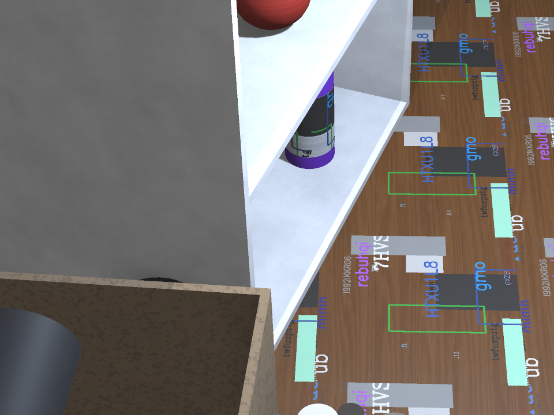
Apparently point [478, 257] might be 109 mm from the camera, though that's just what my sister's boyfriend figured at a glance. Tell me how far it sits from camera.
Point [478, 257] sits about 1268 mm away.
